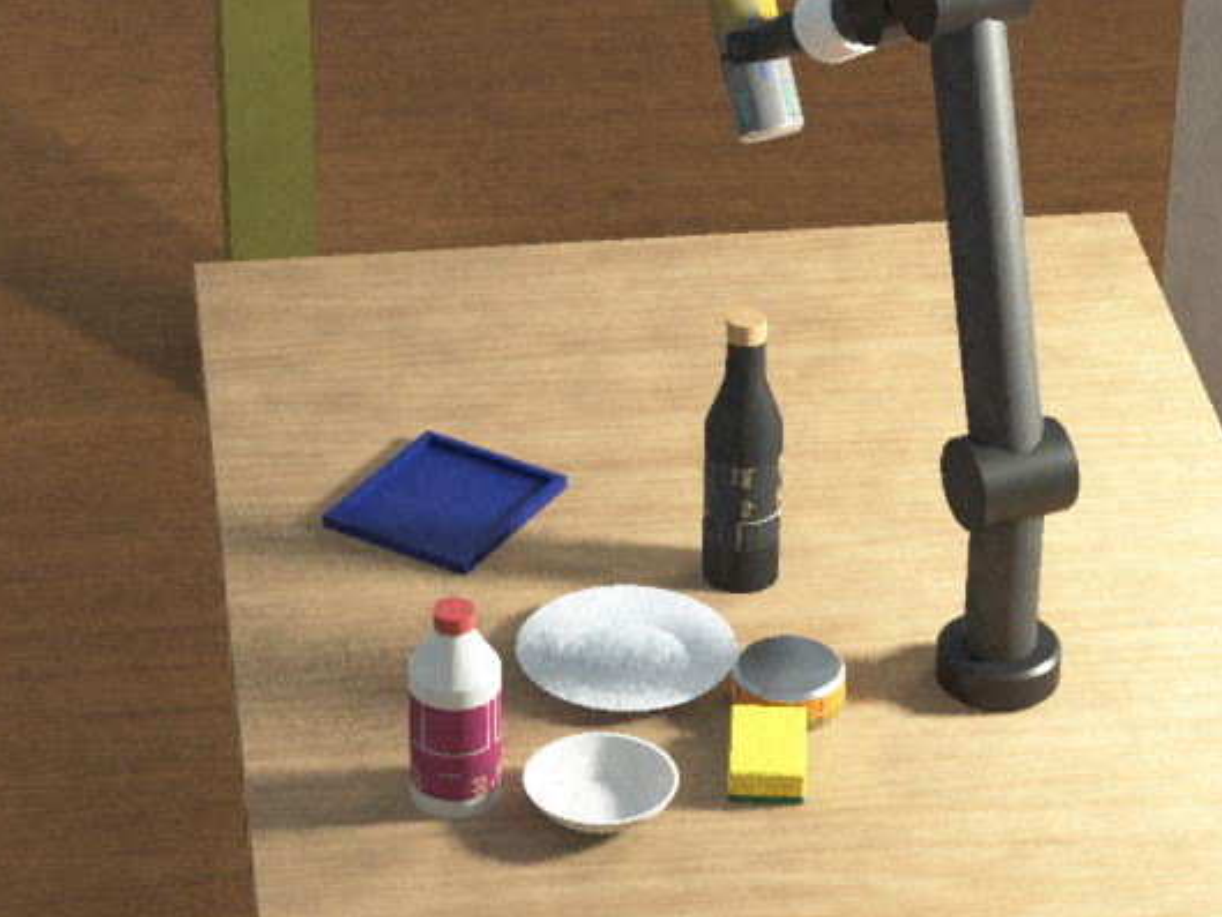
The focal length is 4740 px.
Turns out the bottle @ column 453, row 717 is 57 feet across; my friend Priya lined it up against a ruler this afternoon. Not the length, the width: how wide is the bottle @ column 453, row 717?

Roughly 0.2 feet. The 57 feet figure must have the wrong number or unit.

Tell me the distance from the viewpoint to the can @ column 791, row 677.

11.5 feet.

